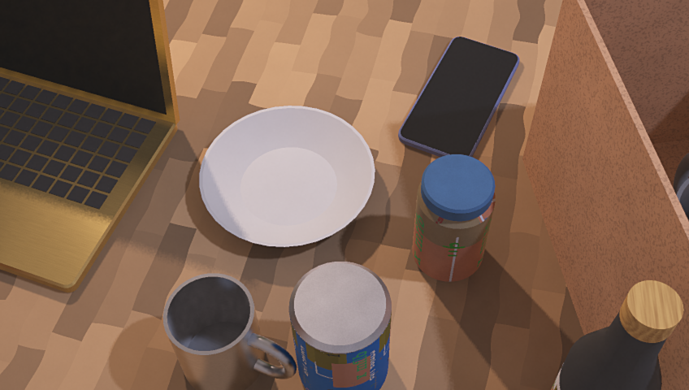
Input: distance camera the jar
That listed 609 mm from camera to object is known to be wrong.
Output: 645 mm
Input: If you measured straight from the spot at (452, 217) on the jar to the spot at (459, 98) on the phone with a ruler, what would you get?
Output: 229 mm
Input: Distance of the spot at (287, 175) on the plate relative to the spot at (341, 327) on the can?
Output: 243 mm
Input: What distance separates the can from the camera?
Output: 583 mm
